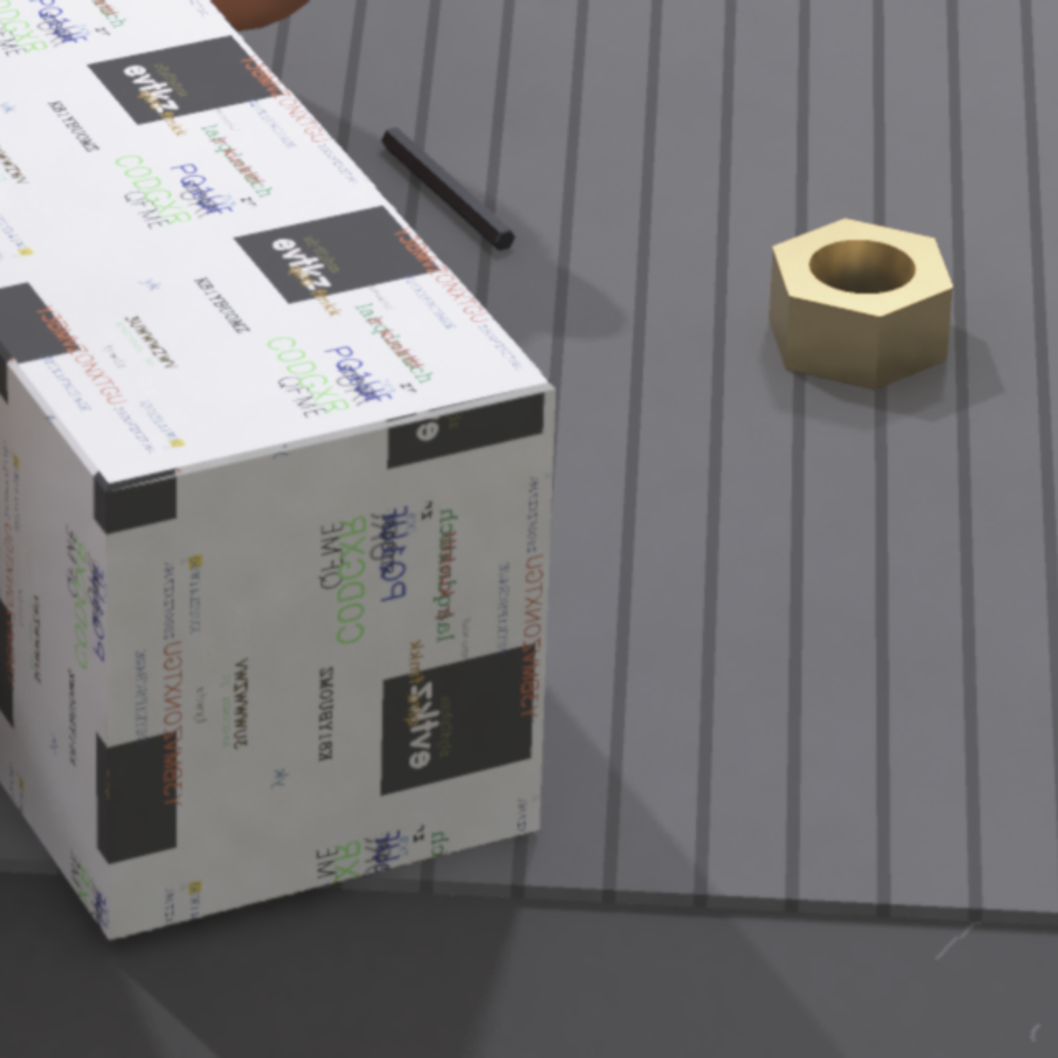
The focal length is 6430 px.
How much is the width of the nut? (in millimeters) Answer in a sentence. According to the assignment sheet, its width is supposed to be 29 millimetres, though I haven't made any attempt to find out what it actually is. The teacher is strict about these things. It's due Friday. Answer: I'd estimate 28 millimetres.
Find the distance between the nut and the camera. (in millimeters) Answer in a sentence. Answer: I'd estimate 991 millimetres.
